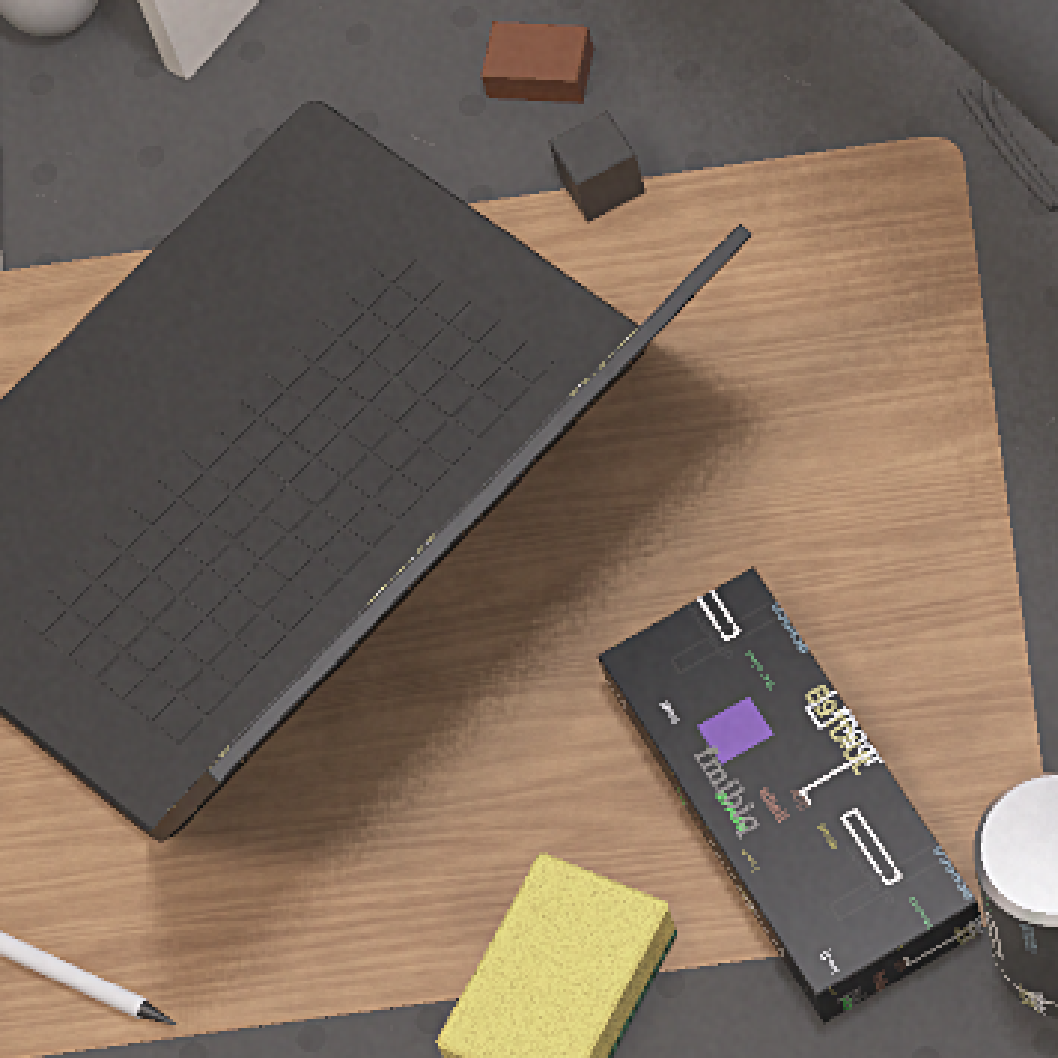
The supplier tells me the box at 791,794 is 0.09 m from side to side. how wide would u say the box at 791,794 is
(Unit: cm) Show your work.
Real span = 9.0 cm, as given
No estimate is needed, so the answer is 9.0 cm.
